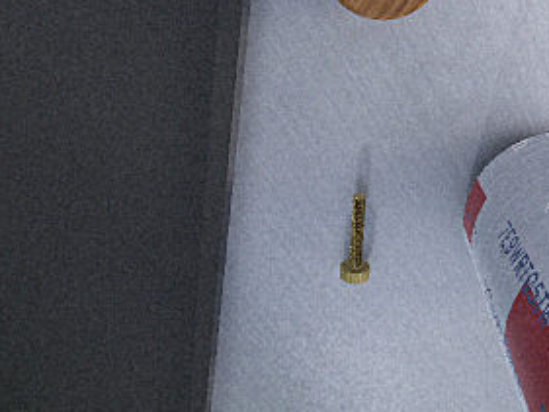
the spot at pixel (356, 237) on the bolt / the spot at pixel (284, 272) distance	37 mm.
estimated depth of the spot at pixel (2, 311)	254 mm.
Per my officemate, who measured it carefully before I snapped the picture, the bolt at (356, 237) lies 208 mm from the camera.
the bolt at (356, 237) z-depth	208 mm.
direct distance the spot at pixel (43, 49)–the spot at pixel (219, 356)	138 mm.
